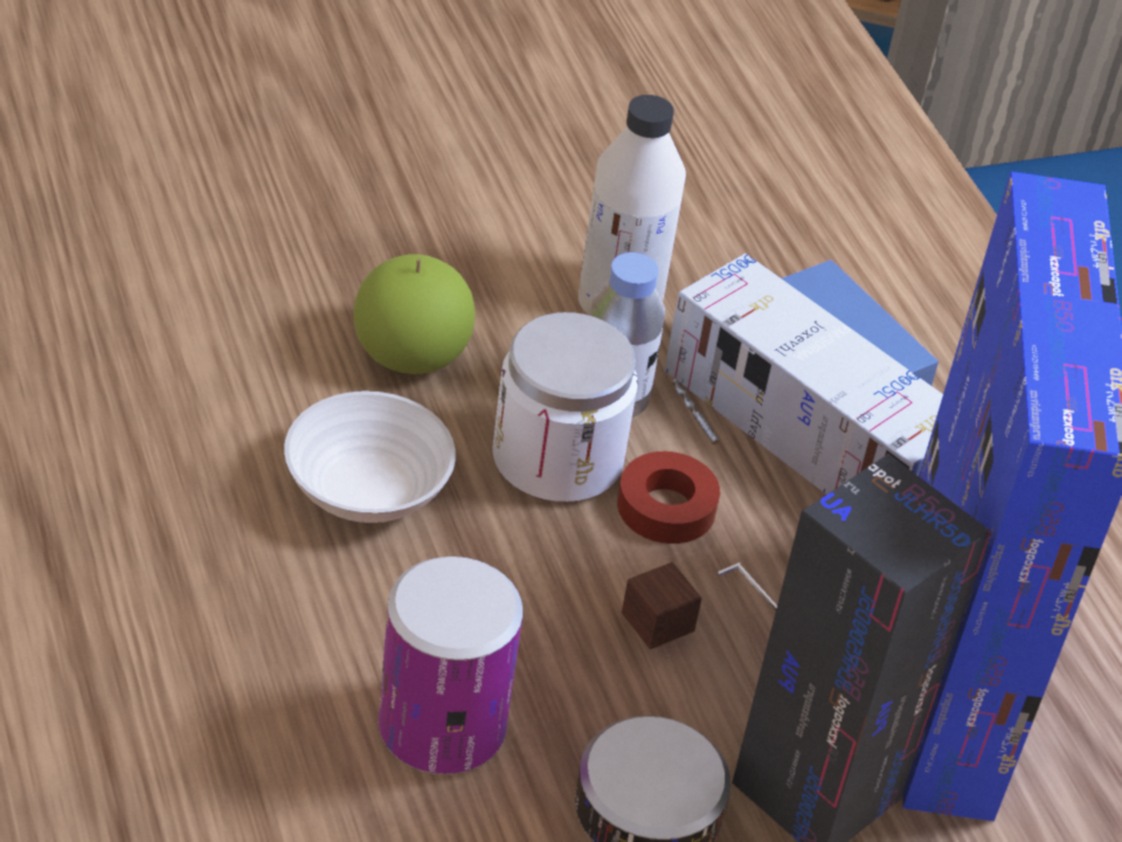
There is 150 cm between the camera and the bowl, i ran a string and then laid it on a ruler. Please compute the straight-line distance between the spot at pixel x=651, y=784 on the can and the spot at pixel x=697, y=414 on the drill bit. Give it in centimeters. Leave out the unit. 34
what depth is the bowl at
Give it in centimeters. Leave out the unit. 150
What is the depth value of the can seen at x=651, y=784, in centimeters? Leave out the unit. 130
